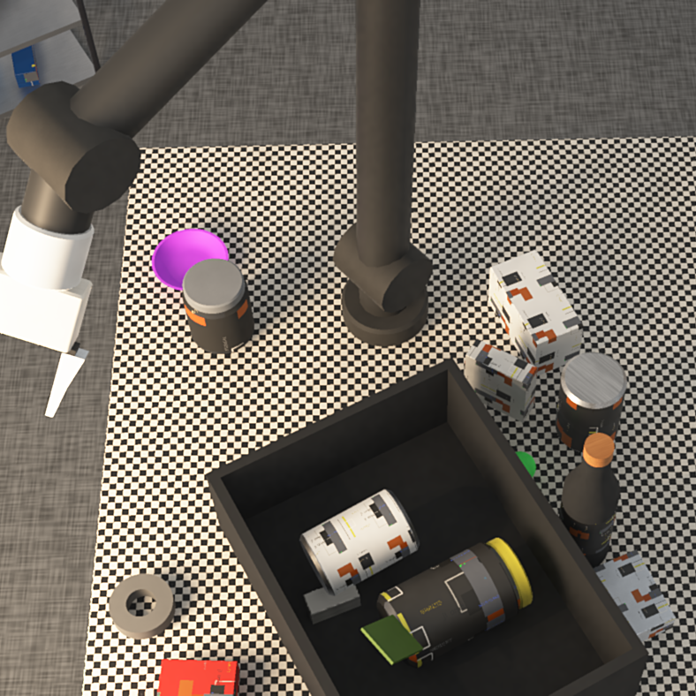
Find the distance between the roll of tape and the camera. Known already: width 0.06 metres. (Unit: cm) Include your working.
True size ≈ 6.0 cm, as given
Edges: (110, 616), (172, 596)
Apparent size = √((172 - 110)² + (616 - 596)²) = 65 px
Focal length ≈ 1560 px
Depth = focal length · true size / apparent size = 1560 · 6.0 / 65 = 144.0 cm
